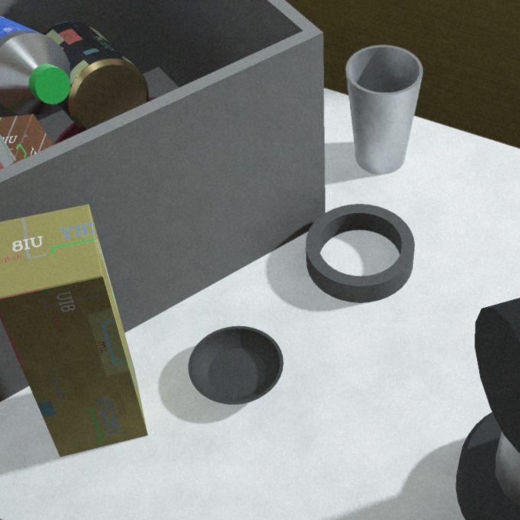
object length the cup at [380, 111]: 0.12 meters
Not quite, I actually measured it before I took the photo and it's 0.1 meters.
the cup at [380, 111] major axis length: 0.1 meters
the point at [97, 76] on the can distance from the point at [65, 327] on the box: 0.23 meters
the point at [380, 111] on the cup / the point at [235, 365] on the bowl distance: 0.22 meters
